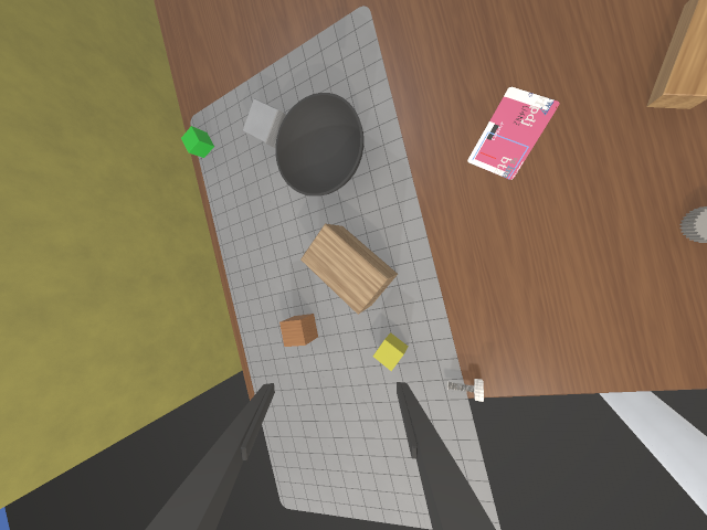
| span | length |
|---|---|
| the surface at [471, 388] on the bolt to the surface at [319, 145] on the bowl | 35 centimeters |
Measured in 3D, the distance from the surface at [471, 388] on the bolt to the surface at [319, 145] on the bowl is 35 centimeters.
